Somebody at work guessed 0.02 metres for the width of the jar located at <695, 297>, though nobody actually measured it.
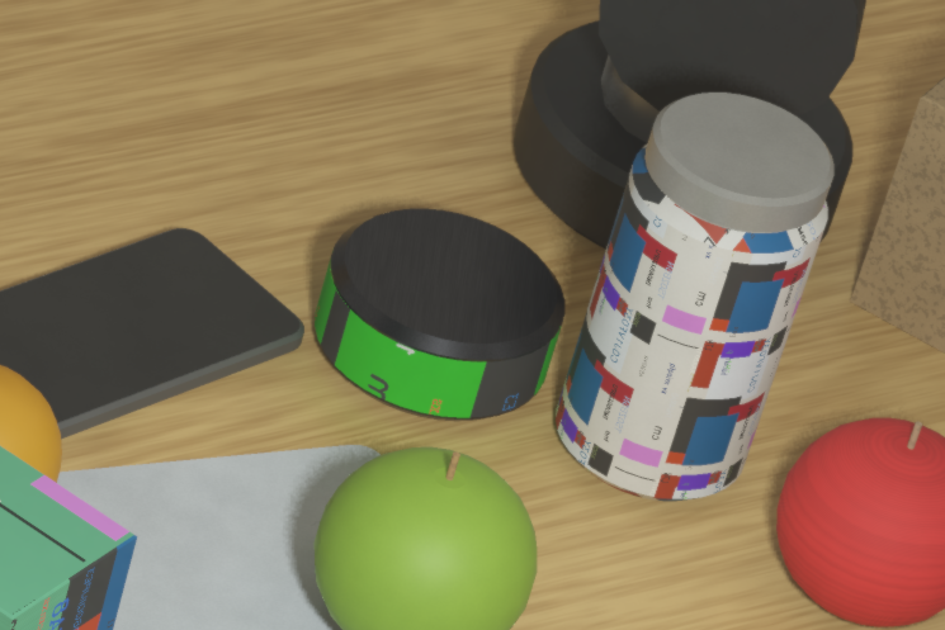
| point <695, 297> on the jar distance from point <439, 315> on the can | 0.1 metres |
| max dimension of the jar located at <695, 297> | 0.14 metres |
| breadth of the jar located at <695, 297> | 0.07 metres |
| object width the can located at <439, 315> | 0.08 metres |
